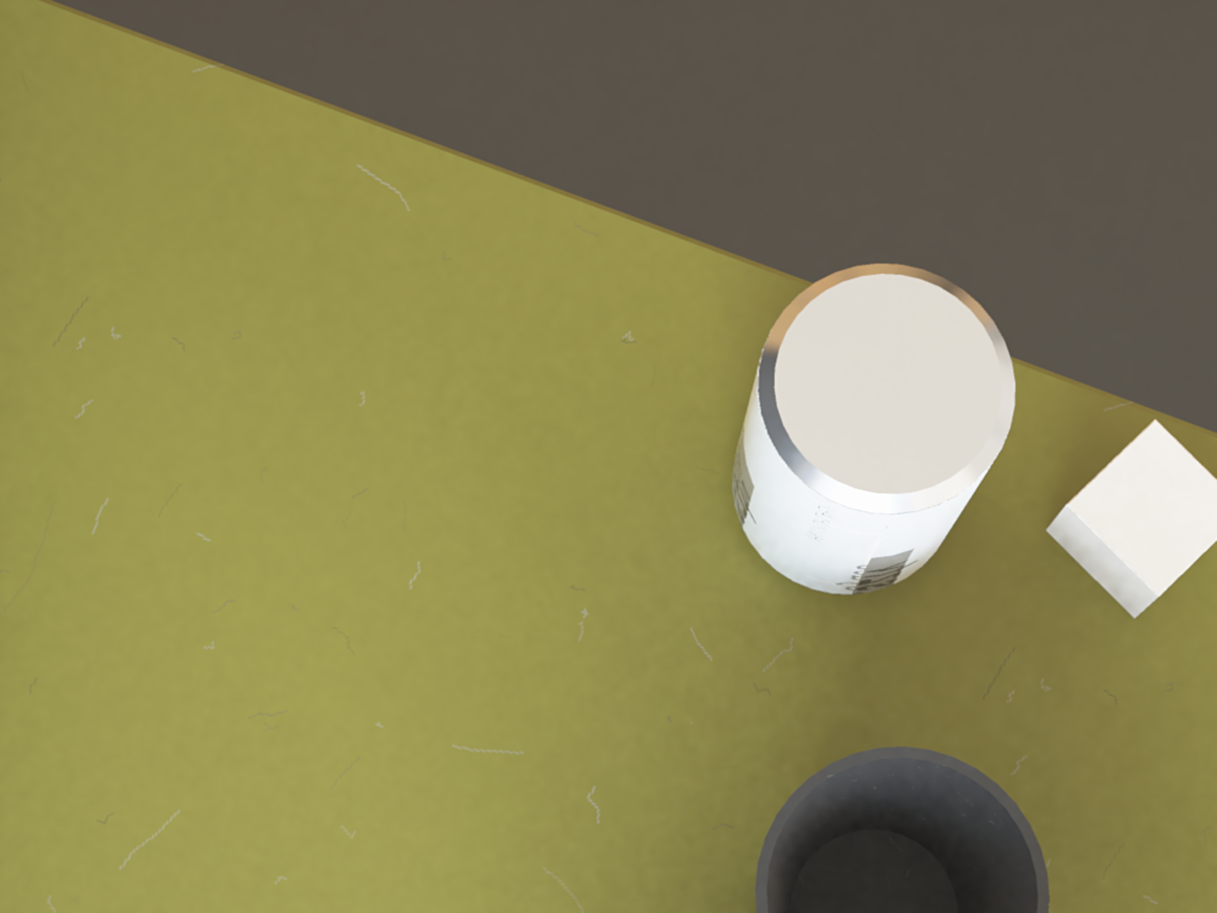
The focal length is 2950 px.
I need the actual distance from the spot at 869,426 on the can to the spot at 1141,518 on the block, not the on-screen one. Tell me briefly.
Estimated: 12.1 cm.
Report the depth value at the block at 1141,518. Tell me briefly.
Its depth is about 83.1 cm.
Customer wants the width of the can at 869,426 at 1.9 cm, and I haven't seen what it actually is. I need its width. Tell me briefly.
About 6.4 cm.
